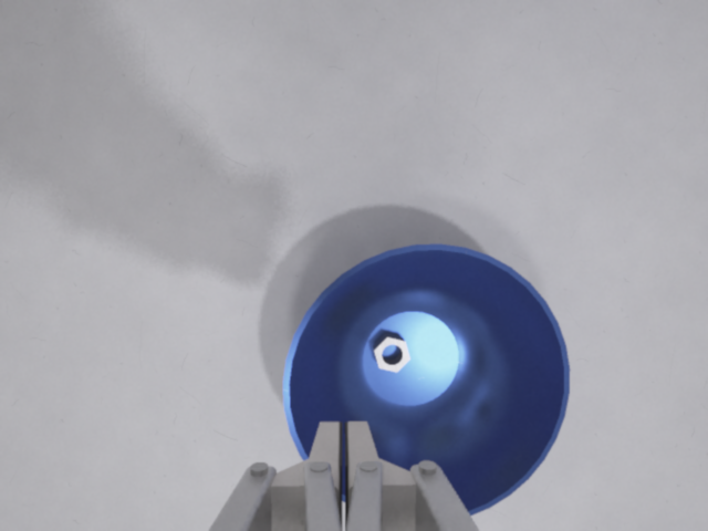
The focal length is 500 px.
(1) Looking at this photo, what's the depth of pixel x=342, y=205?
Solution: approx. 29.7 cm
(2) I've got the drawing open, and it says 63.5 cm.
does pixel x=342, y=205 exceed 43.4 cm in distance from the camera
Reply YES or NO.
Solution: YES
